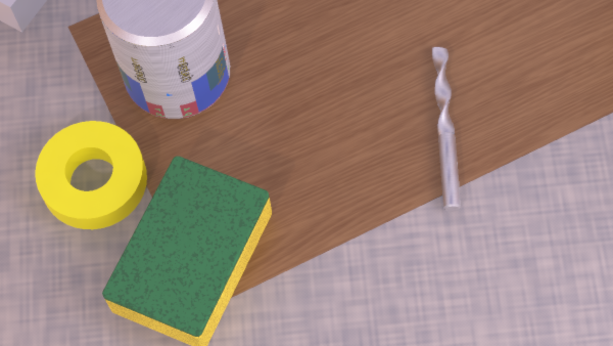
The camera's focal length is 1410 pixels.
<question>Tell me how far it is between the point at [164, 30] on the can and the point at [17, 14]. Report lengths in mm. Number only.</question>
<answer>163</answer>
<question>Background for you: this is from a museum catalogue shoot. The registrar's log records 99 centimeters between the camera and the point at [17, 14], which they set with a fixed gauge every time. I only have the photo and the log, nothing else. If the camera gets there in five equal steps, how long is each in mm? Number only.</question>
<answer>198</answer>
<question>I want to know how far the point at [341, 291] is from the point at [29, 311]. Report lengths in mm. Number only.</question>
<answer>203</answer>
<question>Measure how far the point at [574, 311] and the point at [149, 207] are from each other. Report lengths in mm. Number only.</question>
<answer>282</answer>
